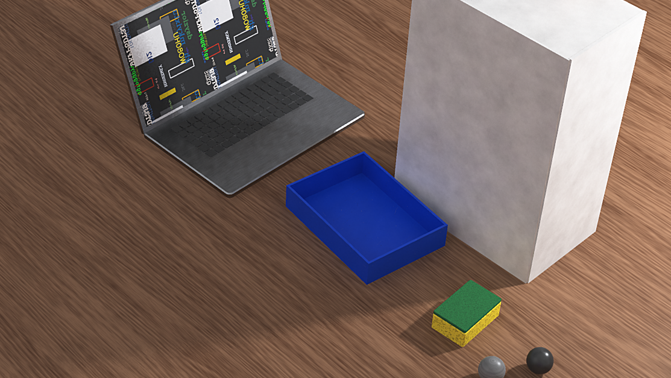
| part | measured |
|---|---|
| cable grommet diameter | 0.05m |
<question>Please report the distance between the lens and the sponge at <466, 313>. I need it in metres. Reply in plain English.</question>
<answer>The distance from the camera to the sponge at <466, 313> is 2.2m.</answer>
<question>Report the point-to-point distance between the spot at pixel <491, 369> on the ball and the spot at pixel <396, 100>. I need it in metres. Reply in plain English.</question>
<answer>The segment joining the spot at pixel <491, 369> on the ball and the spot at pixel <396, 100> has a length of 0.73m.</answer>
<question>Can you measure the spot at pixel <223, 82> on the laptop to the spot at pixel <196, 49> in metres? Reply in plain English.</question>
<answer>The direct distance between the spot at pixel <223, 82> on the laptop and the spot at pixel <196, 49> works out to 0.1m.</answer>
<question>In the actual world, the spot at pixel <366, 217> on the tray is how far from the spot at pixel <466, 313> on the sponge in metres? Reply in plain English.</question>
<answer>Straight-line distance, the spot at pixel <366, 217> on the tray to the spot at pixel <466, 313> on the sponge: 0.3m.</answer>
